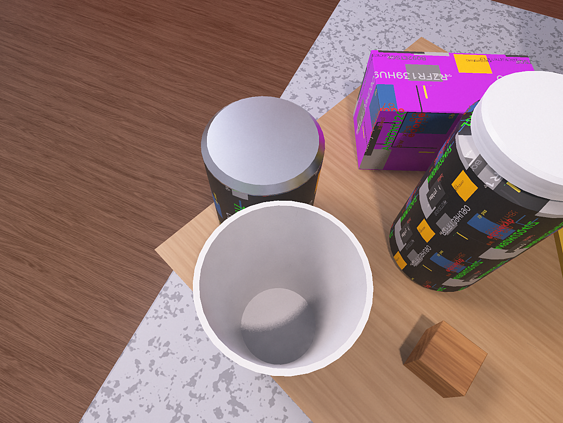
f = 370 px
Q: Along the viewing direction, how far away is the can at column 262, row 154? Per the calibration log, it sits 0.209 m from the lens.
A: 0.209 m
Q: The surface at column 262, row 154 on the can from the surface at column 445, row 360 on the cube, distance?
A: ~0.169 m
